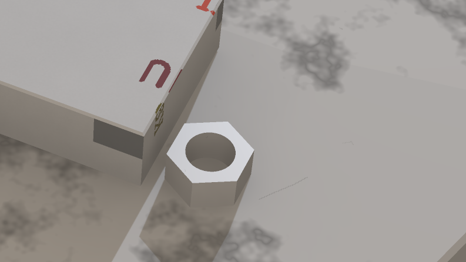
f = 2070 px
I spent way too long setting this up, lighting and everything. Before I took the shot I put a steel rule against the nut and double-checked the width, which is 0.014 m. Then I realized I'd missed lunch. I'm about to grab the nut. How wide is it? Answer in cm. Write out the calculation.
Actual size ≈ 1.4 cm (as stated)
No estimate is needed, so the answer is 1.4 cm.
